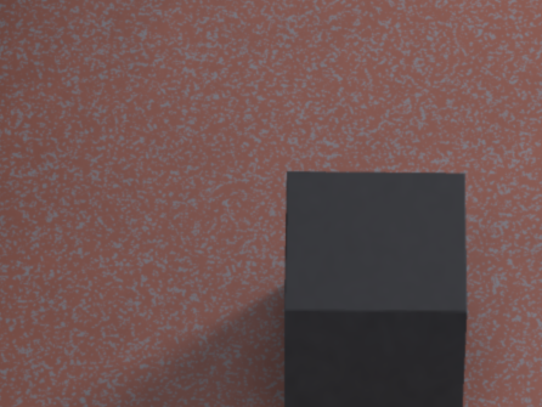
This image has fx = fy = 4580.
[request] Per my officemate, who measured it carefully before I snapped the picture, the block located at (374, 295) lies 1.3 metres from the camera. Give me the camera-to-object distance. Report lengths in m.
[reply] 1.3 m
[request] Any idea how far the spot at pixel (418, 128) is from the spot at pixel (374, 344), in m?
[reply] 0.12 m
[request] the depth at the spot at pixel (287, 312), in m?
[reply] 1.3 m
